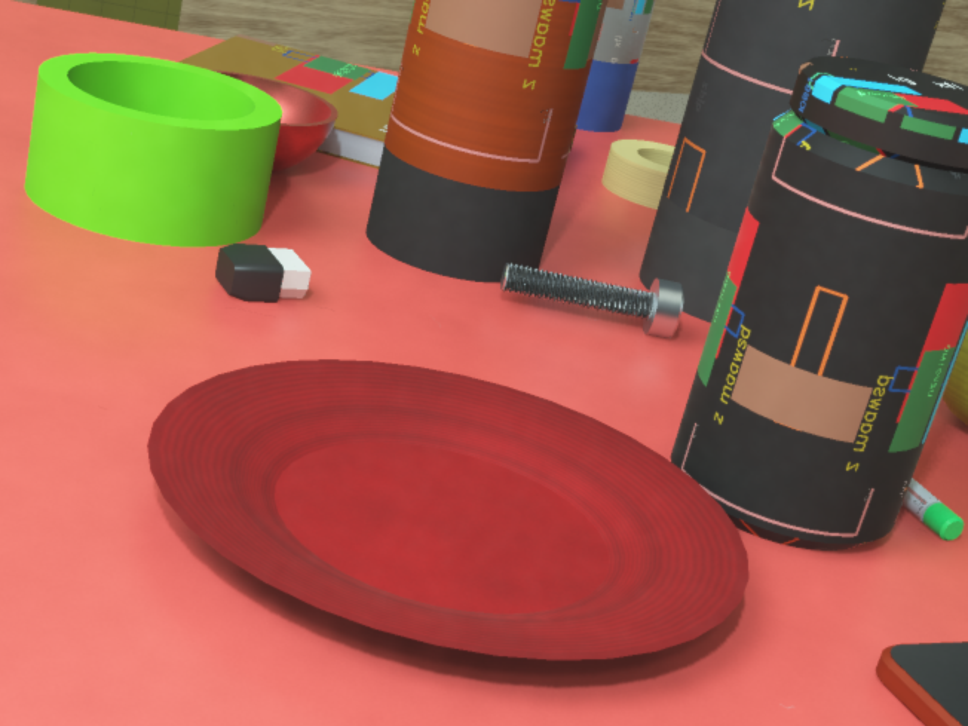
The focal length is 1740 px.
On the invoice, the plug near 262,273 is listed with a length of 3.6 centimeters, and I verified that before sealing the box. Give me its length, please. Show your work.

Physical size = 3.6 cm (as stated)
Answer: 3.6 cm
